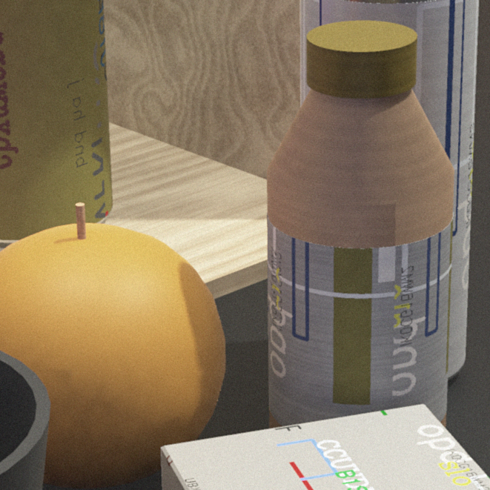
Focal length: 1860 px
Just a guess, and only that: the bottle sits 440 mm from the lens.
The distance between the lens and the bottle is 503 mm.
